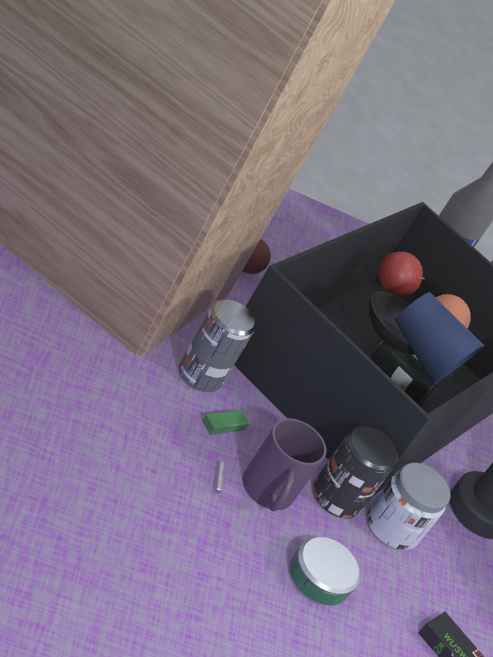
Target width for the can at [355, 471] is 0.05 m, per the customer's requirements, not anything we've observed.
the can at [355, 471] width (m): 0.07
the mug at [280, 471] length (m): 0.12
